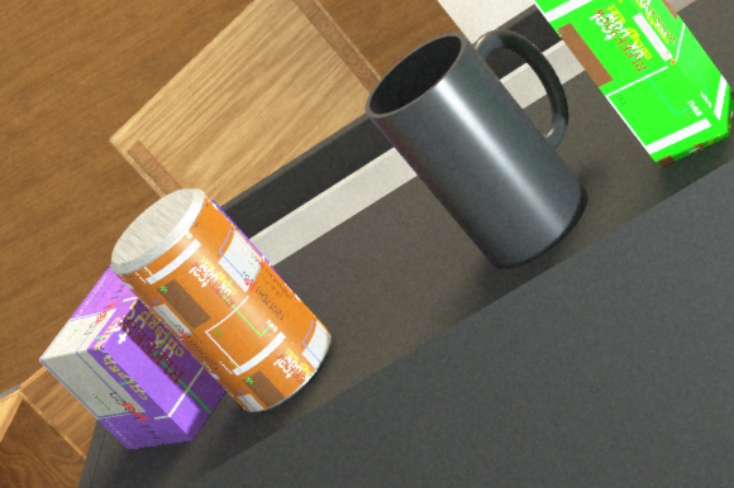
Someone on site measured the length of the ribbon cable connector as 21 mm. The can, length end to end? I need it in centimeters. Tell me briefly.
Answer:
The overall length of the can works out to 13.4 cm.
